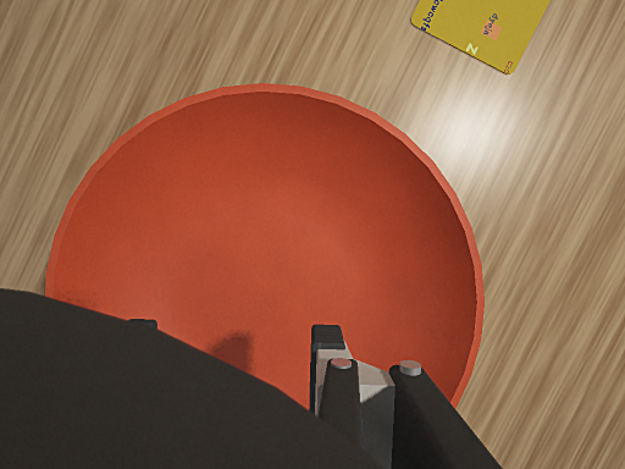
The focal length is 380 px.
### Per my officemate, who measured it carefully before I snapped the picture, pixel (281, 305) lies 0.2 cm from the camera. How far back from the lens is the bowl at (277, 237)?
17.3 cm

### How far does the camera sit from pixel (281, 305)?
It looks closer to 17.5 cm, so I'd double-check that 0.2 cm.

